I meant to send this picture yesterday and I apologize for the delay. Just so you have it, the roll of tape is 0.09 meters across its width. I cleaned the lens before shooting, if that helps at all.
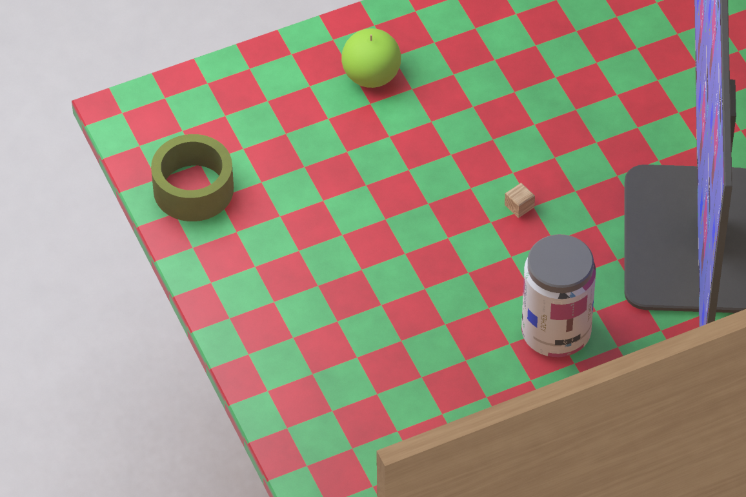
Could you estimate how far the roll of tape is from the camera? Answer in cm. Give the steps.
Physical size = 9.0 cm (from the question)
Edges: (152, 181), (232, 174)
Apparent size = sqrt((232 - 152)^2 + (181 - 174)^2) = 80 px
Focal length ≈ 3370 px
Depth = focal length * physical size / apparent size = 3370 * 9.0 / 80 = 379.1 cm
